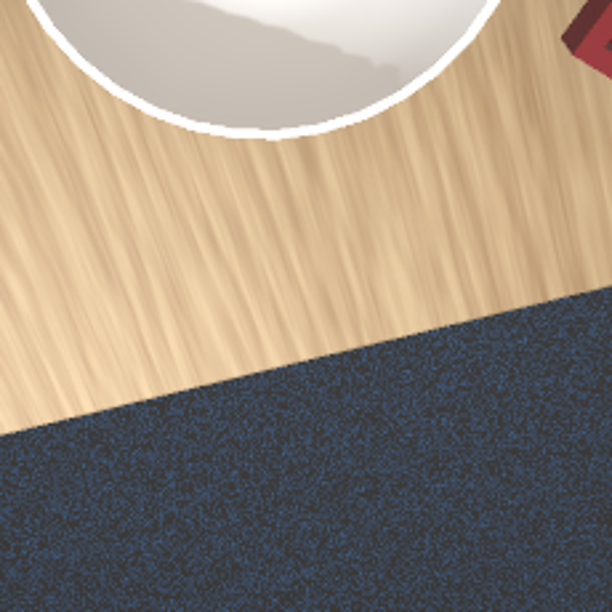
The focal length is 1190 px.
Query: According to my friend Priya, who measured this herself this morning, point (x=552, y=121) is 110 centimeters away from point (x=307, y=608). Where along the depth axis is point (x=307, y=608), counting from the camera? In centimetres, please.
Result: 141
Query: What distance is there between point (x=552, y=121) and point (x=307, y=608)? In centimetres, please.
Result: 110
